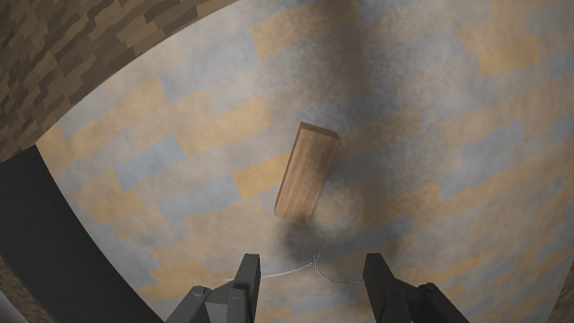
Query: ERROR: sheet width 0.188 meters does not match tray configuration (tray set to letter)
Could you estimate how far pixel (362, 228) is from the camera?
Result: 0.396 meters.
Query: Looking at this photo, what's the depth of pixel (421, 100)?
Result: 0.32 meters.
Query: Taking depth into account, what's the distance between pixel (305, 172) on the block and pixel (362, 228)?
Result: 0.143 meters.
